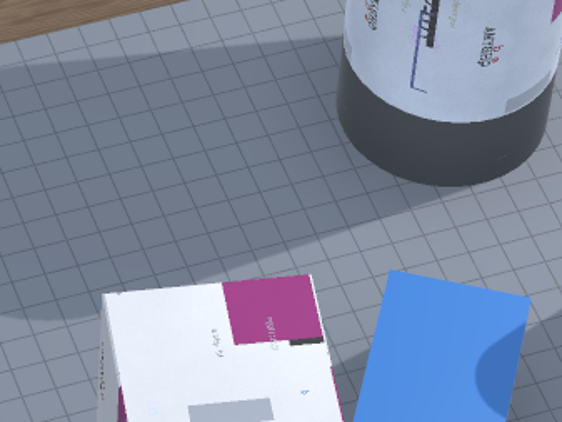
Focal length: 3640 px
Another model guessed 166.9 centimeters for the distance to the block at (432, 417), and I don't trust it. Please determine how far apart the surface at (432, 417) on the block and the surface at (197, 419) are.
21.9 centimeters
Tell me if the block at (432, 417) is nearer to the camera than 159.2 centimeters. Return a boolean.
true
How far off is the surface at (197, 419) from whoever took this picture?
115 centimeters
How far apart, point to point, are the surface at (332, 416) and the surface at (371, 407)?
20 centimeters
